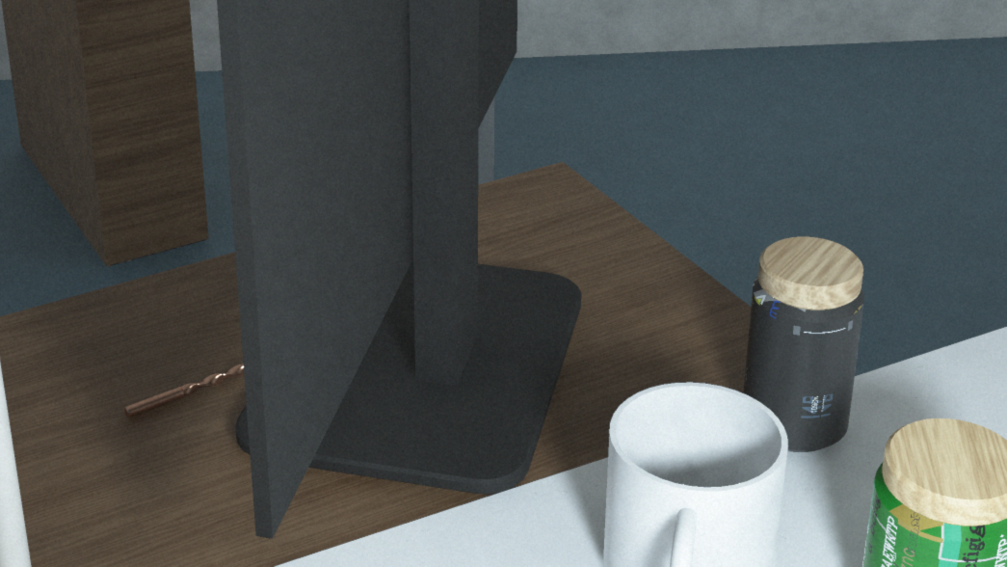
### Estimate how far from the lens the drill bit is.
1008 mm from the camera.

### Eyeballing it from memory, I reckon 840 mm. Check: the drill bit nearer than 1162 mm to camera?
Yep.

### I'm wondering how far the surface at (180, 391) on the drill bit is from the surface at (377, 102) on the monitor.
It's about 255 mm.

